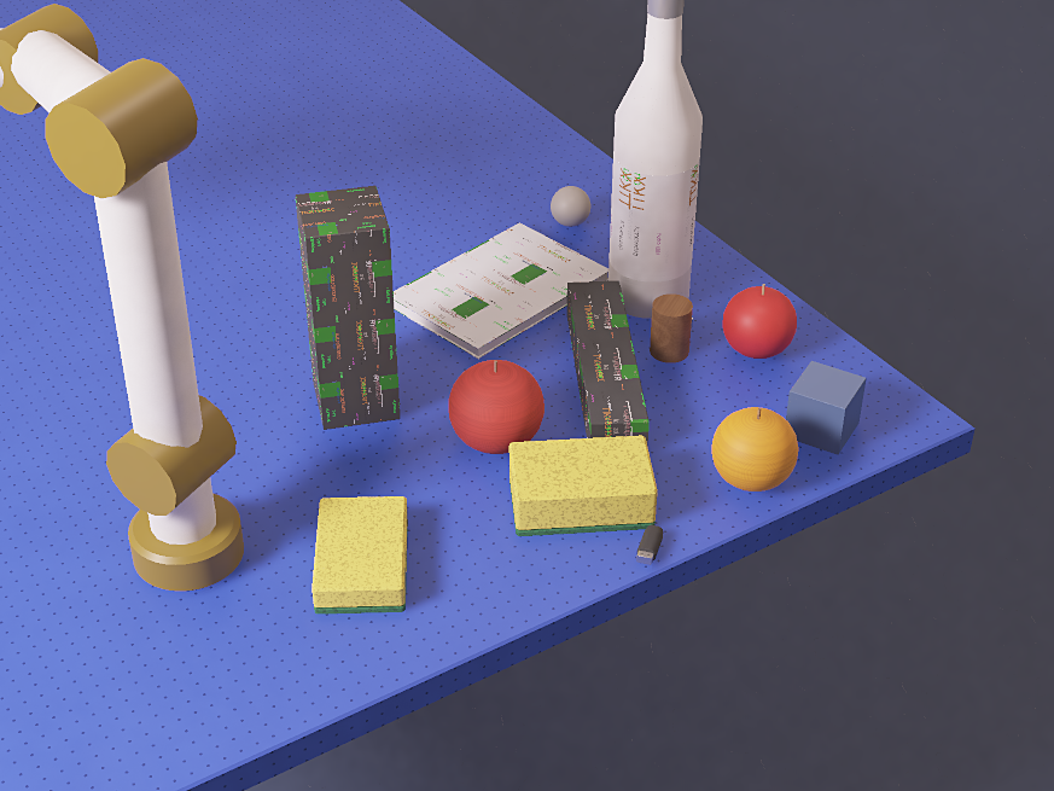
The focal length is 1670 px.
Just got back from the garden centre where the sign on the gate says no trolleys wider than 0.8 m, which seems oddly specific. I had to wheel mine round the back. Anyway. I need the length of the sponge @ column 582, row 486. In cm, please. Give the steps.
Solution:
Distance from the camera ≈ 129.5 cm
Edges: (511, 489), (654, 481)
Apparent span = √((654 − 511)² + (489 − 481)²) = 143 px
True span = distance from the camera × apparent span ÷ focal length = 129.5 × 143 ÷ 1670 = 11.1 cm
